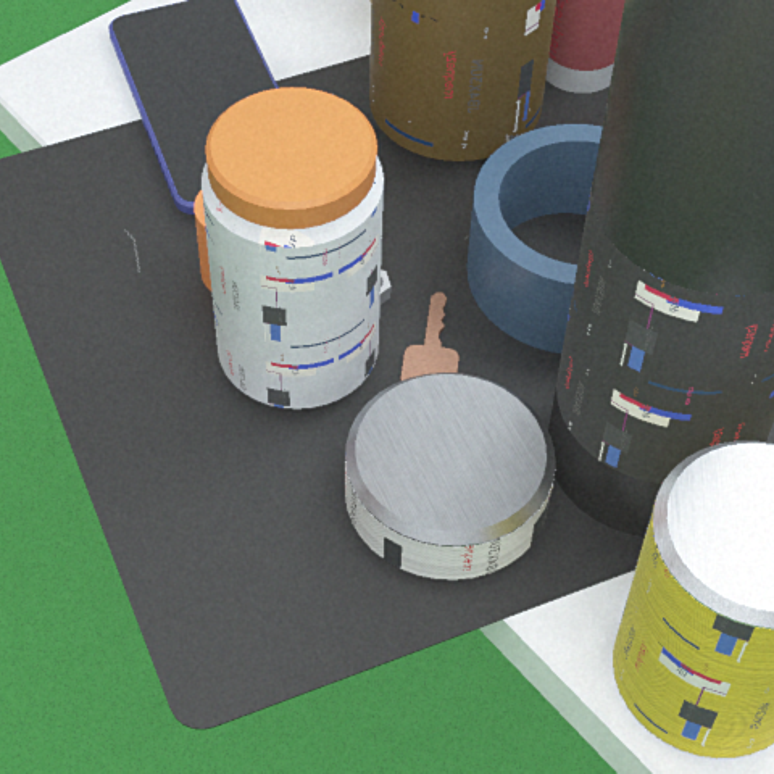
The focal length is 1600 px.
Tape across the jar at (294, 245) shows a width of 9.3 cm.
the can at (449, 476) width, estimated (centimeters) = 11.2
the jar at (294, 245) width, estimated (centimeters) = 9.3
